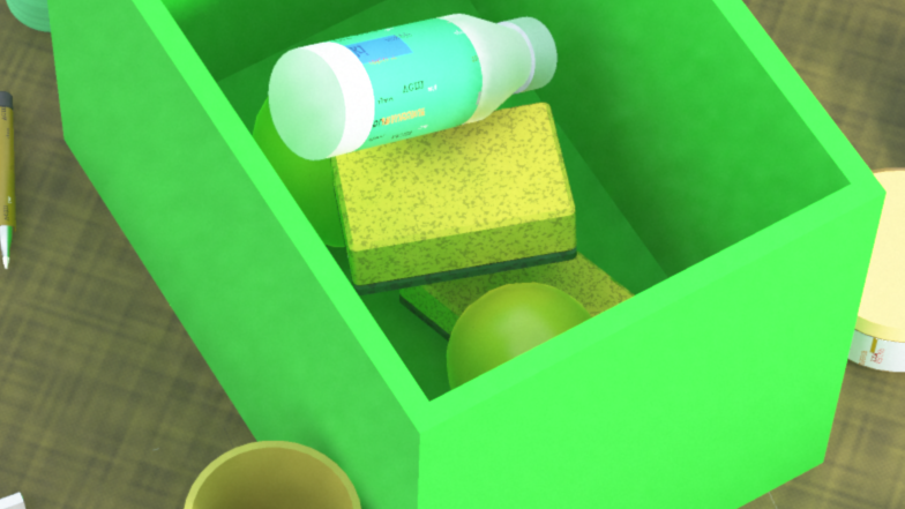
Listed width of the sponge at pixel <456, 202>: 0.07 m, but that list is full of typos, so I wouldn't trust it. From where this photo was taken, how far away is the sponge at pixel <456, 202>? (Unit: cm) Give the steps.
Real size ≈ 6.1 cm
Endpoints: (441, 130), (468, 277)
Size in the image = √((468 - 441)² + (277 - 130)²) = 149 px
Focal length ≈ 3850 px
Distance = focal length · real size / size in the image = 3850 · 6.1 / 149 = 157.6 cm
